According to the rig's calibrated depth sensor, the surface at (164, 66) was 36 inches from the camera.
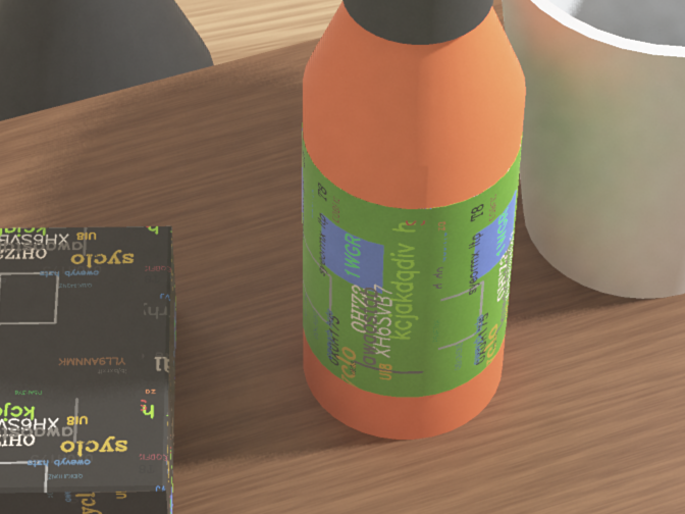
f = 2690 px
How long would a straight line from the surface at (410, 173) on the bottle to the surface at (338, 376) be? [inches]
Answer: 3.3 inches
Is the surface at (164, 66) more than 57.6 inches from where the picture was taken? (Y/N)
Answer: N
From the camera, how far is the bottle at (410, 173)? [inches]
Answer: 24.7 inches
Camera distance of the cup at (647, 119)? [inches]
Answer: 26.4 inches
